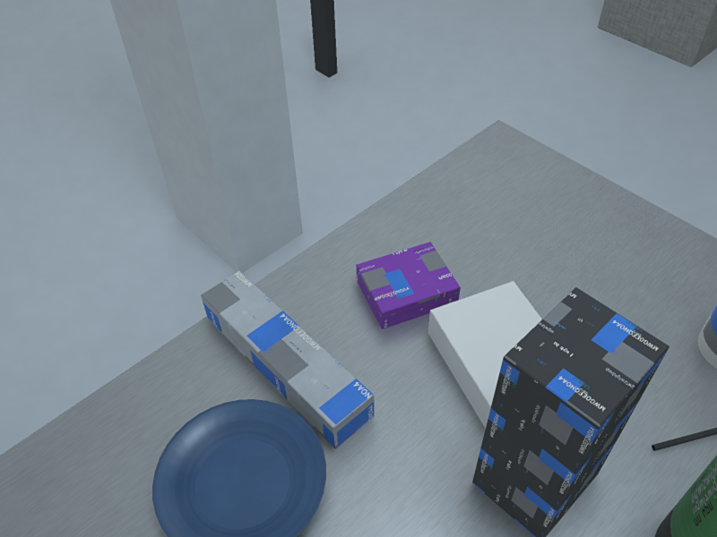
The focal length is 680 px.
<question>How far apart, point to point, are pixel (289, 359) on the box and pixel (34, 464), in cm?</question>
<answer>24 centimeters</answer>
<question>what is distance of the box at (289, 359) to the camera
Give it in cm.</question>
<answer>61 centimeters</answer>
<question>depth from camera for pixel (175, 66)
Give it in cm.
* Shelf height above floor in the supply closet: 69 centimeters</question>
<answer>151 centimeters</answer>
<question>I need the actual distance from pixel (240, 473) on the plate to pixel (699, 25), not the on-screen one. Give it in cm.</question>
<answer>258 centimeters</answer>
